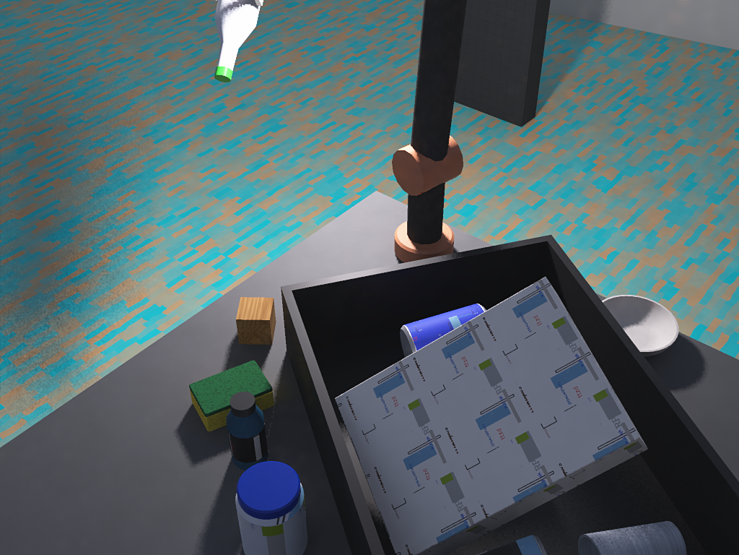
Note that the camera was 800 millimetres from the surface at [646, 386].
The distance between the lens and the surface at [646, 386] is 800 millimetres.
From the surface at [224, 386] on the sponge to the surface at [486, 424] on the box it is 284 millimetres.
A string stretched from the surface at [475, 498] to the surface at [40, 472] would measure 412 millimetres.
